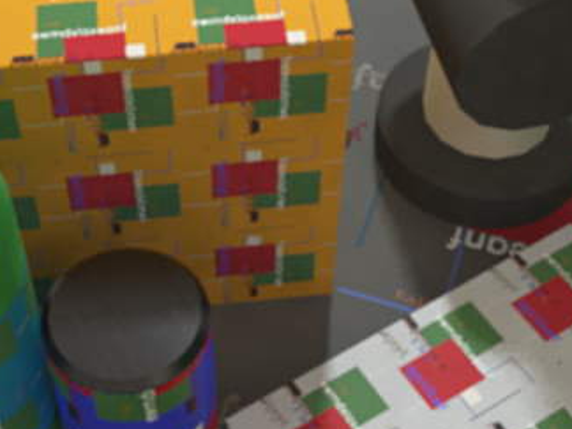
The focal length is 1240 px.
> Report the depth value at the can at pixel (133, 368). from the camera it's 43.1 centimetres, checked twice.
43.1 centimetres
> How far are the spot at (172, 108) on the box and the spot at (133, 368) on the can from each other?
about 9.3 centimetres
